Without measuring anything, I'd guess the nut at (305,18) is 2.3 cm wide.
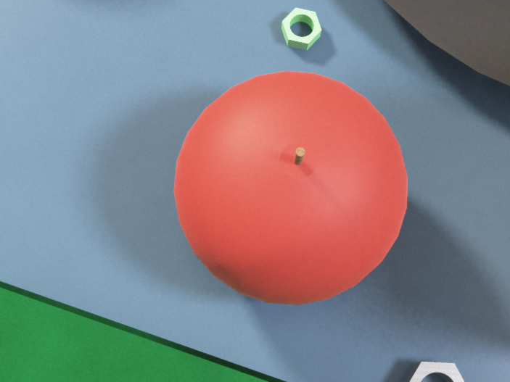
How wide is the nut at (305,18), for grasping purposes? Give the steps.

Distance ≈ 33.7 cm
Endpoints: (281, 24), (320, 33)
Span in pixels = √((320 − 281)² + (33 − 24)²) = 40 px
Focal length ≈ 920 px
Actual span = distance × span in pixels / focal length = 33.7 × 40 / 920 = 1.5 cm
